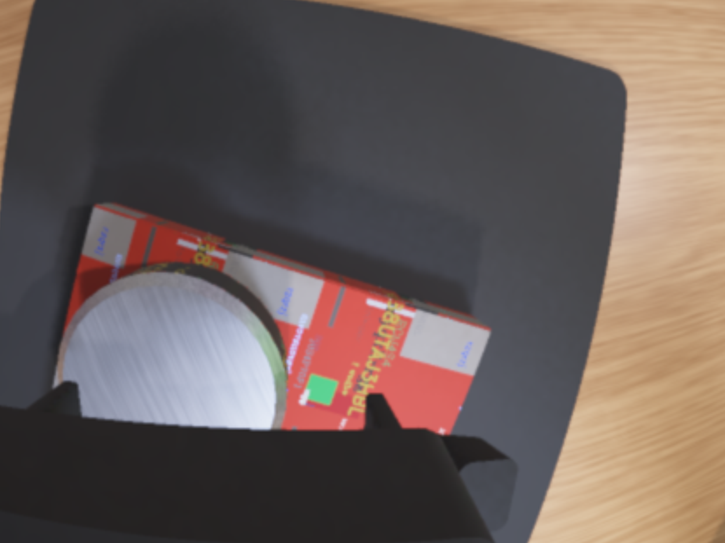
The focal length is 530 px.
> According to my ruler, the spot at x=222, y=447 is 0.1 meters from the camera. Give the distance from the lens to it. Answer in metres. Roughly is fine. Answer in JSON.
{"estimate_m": 0.1}
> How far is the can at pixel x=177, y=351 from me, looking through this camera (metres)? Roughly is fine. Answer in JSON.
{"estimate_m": 0.21}
